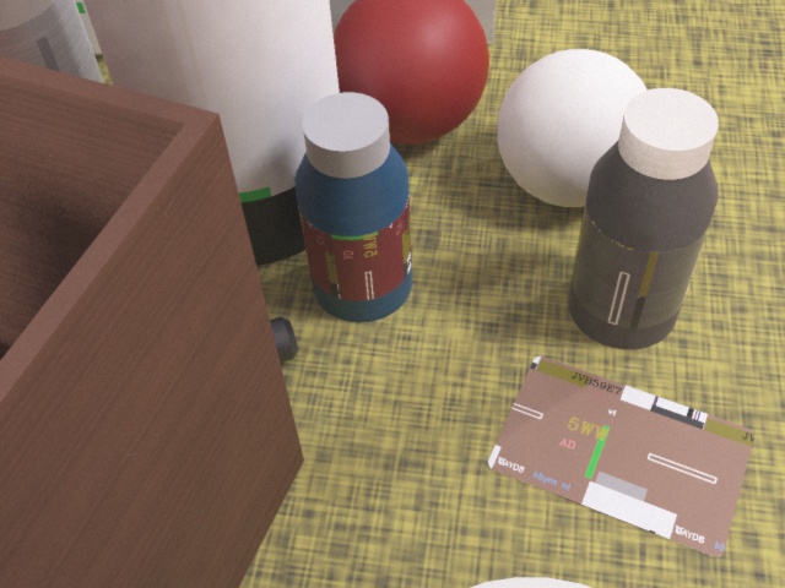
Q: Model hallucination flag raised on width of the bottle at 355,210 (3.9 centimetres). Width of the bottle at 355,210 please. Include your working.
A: Depth ≈ 34.6 cm
Edges: (300, 210), (409, 203)
Apparent size = sqrt((409 - 300)^2 + (210 - 203)^2) = 109 px
Focal length ≈ 940 px
Physical size = depth * apparent size / focal length = 34.6 * 109 / 940 = 4.0 cm
